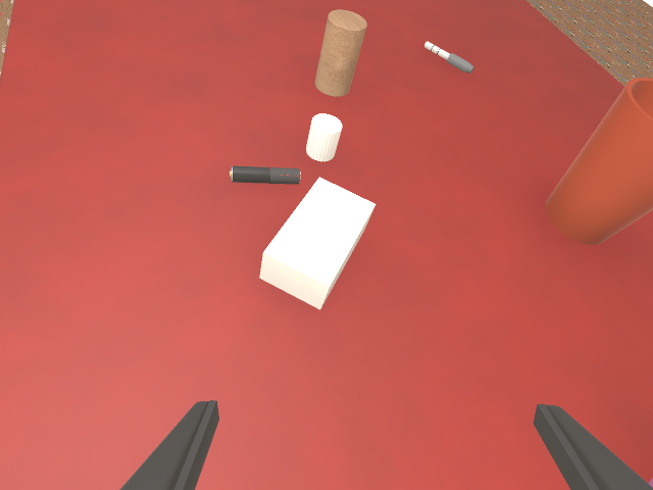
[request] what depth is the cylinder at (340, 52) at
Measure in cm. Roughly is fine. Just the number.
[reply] 32
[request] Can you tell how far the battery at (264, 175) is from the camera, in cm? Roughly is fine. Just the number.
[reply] 27
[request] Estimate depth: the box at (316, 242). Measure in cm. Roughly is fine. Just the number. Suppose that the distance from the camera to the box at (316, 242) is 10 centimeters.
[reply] 10
